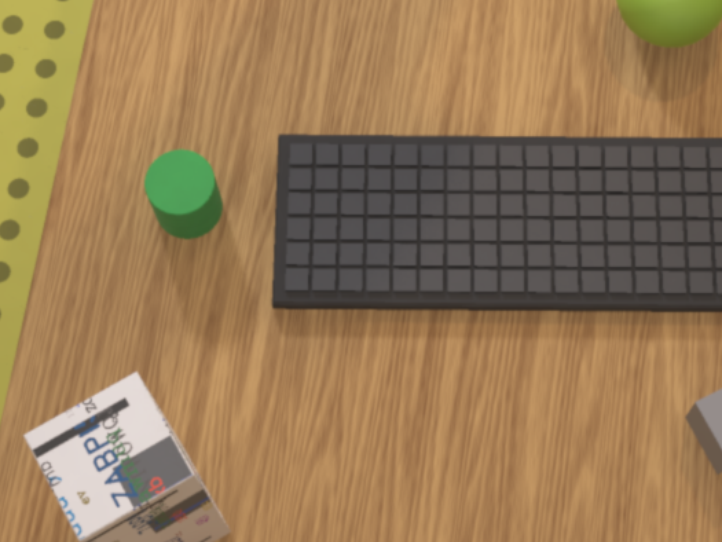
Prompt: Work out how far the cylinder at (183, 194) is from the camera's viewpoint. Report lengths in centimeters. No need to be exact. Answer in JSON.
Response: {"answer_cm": 116}

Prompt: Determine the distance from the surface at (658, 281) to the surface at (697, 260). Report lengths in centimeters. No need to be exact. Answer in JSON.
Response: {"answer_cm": 3}

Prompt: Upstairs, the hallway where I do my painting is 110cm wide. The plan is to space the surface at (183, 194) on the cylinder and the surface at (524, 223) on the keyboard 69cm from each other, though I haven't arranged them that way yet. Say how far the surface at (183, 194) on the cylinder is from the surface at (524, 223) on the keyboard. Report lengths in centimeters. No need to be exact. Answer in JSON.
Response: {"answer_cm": 24}

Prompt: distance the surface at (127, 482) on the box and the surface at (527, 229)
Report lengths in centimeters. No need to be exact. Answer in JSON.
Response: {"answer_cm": 37}

